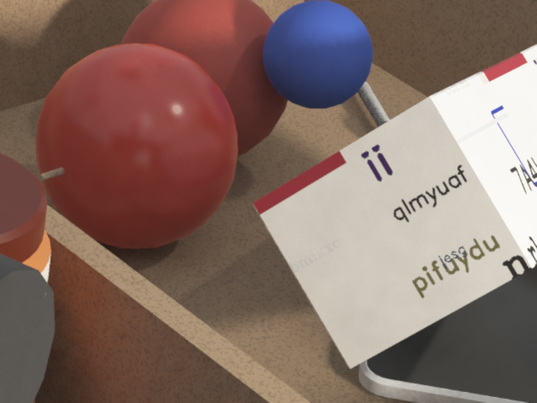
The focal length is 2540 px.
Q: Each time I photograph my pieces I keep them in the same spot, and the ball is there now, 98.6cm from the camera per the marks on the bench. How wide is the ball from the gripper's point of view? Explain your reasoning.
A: Depth ≈ 98.6 cm (given)
Opposite edges: (263, 54), (372, 54)
Span in pixels = 372 - 263 = 109 px
Actual span = depth * span in pixels / focal length = 98.6 * 109 / 2540 = 4.2 cm
